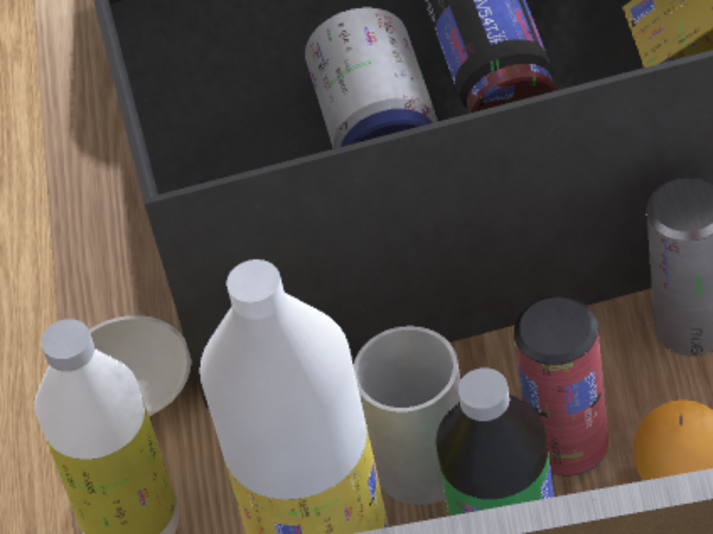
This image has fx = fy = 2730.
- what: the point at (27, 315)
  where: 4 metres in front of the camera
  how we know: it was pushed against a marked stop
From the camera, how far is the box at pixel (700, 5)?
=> 2.35 metres
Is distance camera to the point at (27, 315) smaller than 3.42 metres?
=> no
